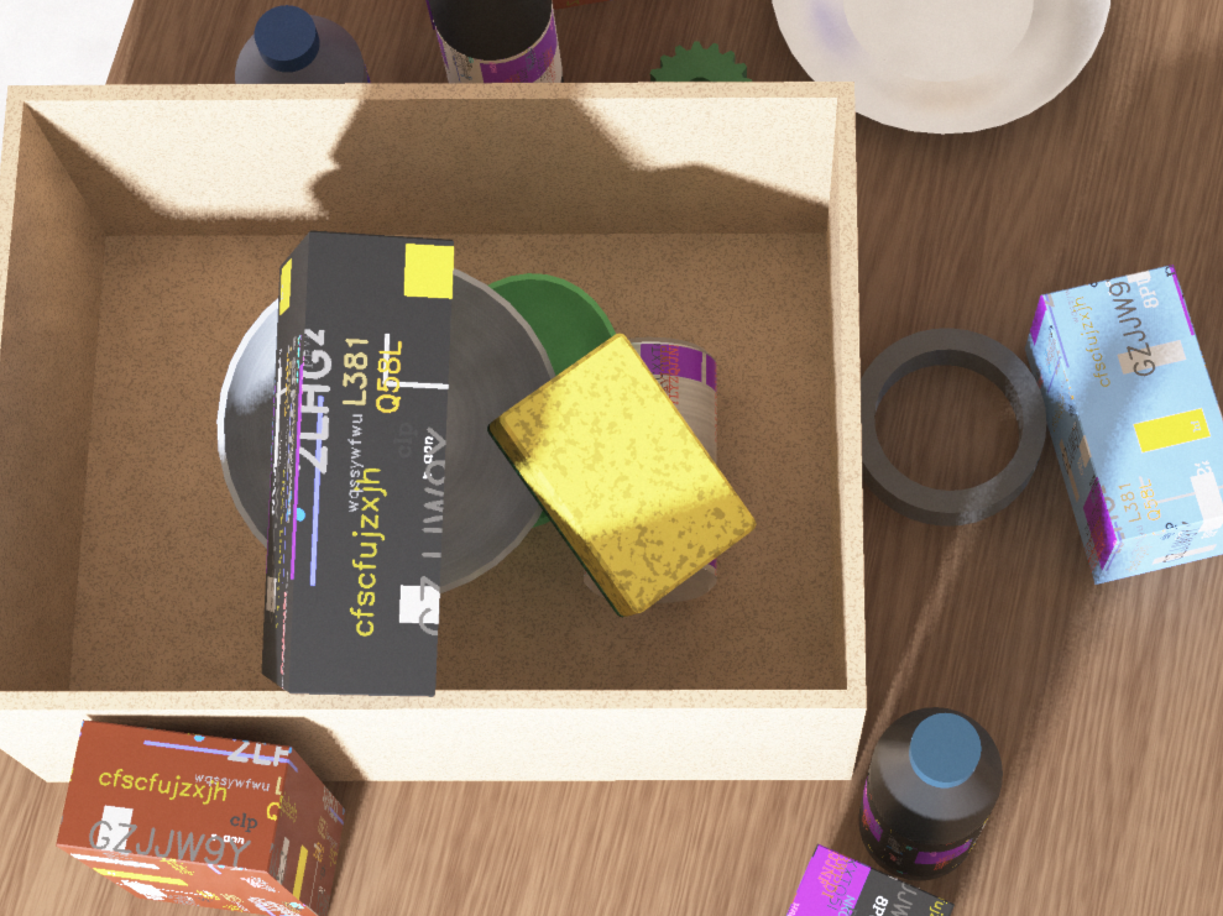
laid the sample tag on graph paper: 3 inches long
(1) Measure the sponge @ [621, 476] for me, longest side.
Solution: 4.4 inches
